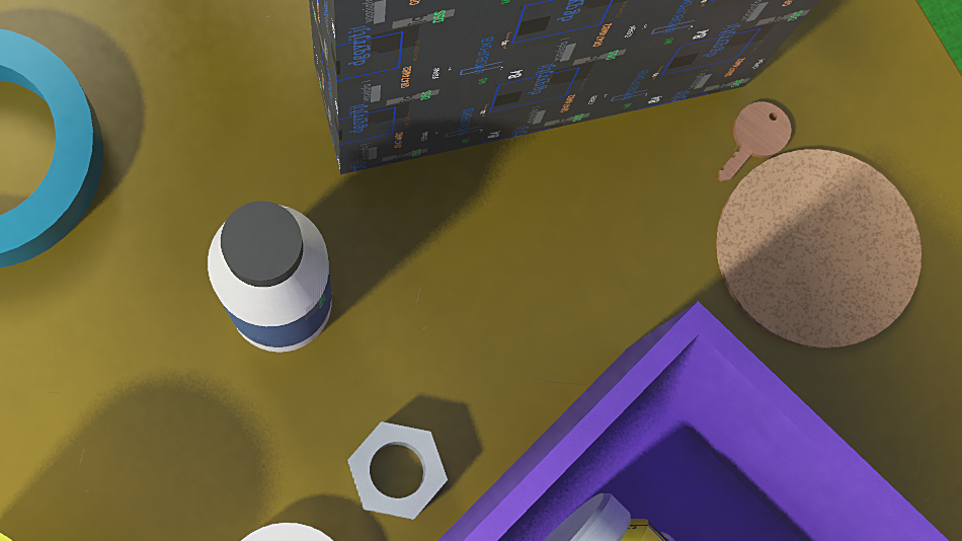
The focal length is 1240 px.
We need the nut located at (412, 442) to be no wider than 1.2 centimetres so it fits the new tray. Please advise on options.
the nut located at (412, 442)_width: 4.3 centimetres
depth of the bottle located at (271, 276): 45.2 centimetres
